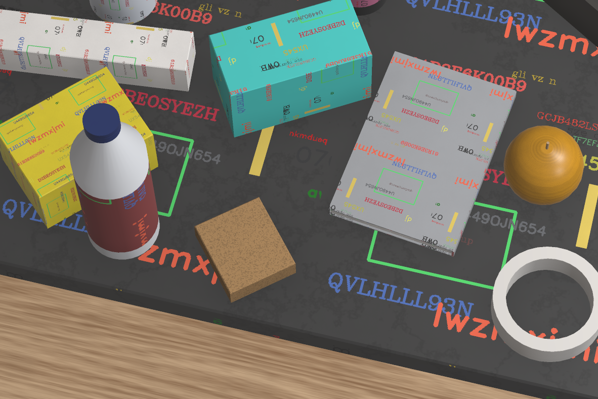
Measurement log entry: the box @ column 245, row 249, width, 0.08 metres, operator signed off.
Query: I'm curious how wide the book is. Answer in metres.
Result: 0.14 metres
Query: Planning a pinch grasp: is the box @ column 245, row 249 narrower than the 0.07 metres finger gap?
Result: no
